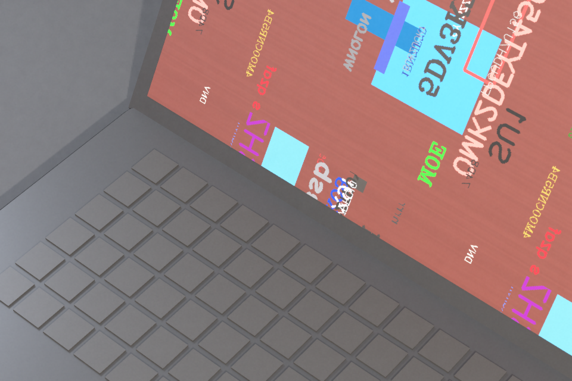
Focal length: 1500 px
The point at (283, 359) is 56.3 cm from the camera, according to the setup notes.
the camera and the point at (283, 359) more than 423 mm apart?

Yes

